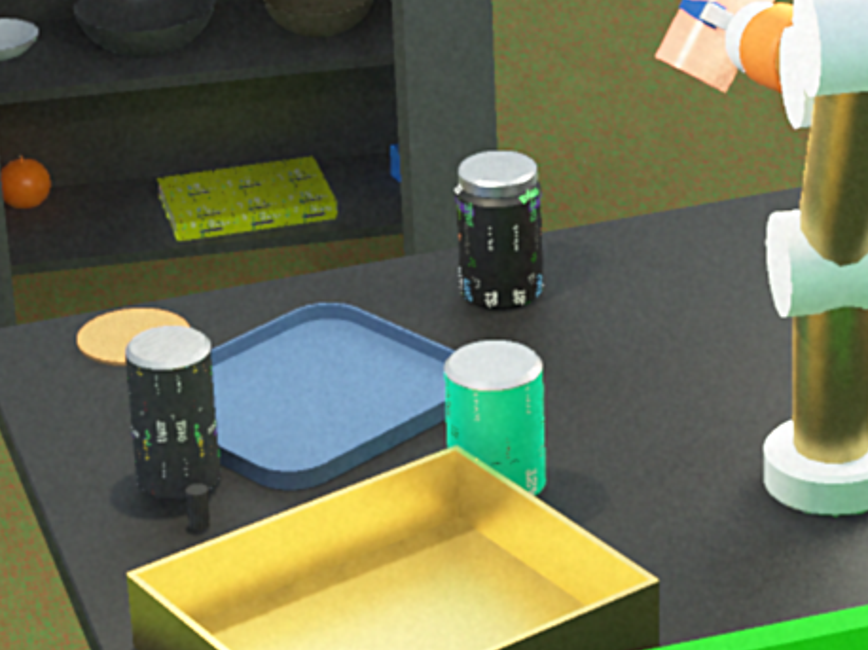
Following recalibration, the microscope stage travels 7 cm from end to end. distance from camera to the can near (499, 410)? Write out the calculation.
Physical size ≈ 7.2 cm
Edge pixels: (448, 421), (543, 417)
Apparent size = √((543 − 448)² + (421 − 417)²) = 95 px
Focal length ≈ 3500 px
Distance = focal length × physical size ÷ apparent size = 3500 × 7.2 ÷ 95 = 265.3 cm
